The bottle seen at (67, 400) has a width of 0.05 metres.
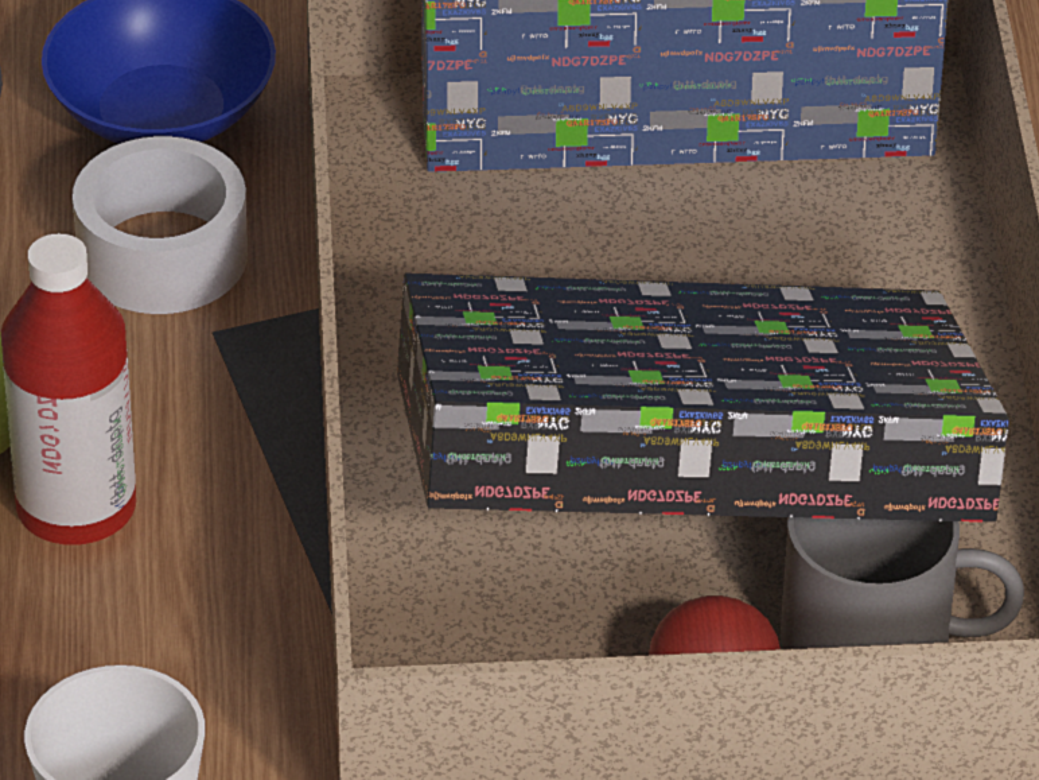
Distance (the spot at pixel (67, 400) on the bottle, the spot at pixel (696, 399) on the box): 0.27 metres
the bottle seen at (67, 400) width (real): 0.05 metres
